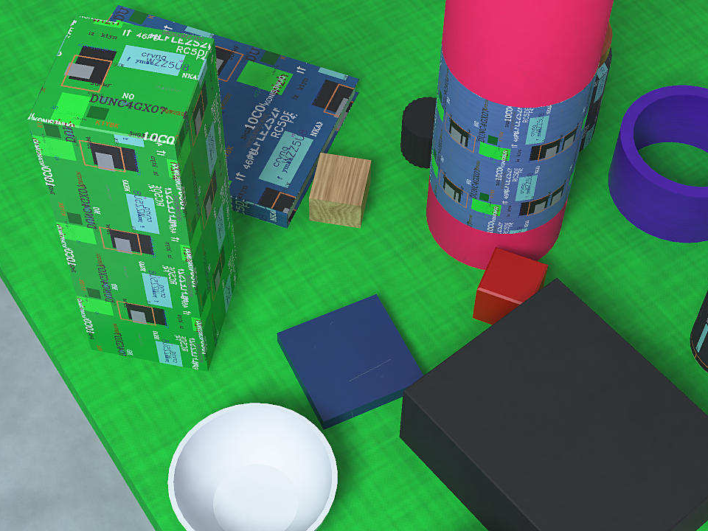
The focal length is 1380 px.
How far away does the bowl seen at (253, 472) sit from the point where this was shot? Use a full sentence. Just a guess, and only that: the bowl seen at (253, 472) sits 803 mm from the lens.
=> Along the camera's viewing axis, the bowl seen at (253, 472) is 778 mm out.
